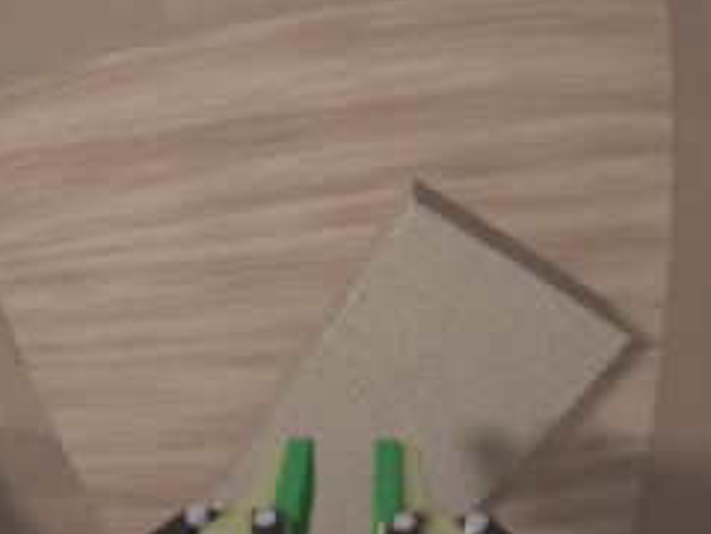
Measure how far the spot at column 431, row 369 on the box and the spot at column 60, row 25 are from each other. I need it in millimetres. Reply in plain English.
Straight-line distance, the spot at column 431, row 369 on the box to the spot at column 60, row 25: 206 mm.
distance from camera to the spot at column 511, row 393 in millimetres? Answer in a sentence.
The z-distance from the camera to the spot at column 511, row 393 is 237 mm.
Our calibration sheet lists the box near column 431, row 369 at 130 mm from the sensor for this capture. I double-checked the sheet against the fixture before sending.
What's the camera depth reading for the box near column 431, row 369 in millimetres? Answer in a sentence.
The box near column 431, row 369 is at a depth of 130 mm.
